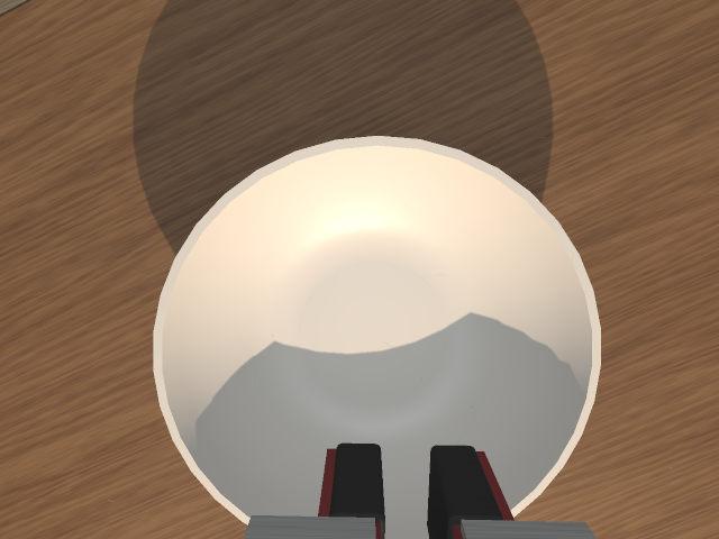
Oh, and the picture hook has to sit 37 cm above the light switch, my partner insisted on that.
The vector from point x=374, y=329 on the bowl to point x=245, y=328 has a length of 5.2 cm.
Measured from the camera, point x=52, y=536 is 21 cm away.
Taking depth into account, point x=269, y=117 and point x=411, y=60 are 5.9 cm apart.
